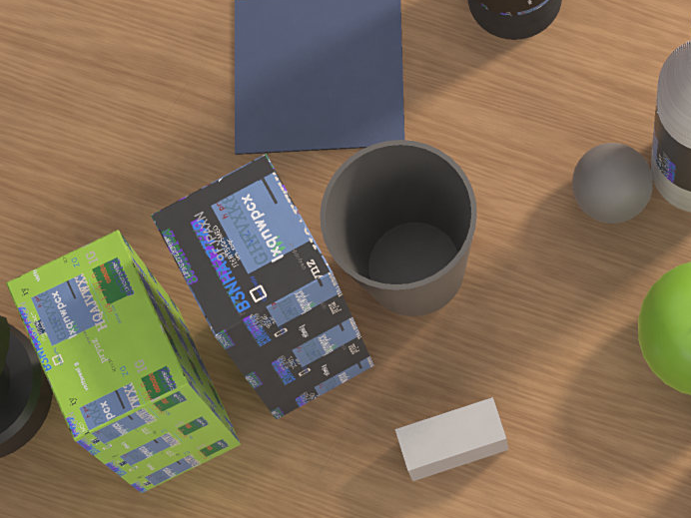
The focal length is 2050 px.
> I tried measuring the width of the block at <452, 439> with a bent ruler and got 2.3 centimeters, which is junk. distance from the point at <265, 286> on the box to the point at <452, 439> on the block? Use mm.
198 mm
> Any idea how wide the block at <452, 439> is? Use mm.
31 mm
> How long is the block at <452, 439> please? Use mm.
58 mm
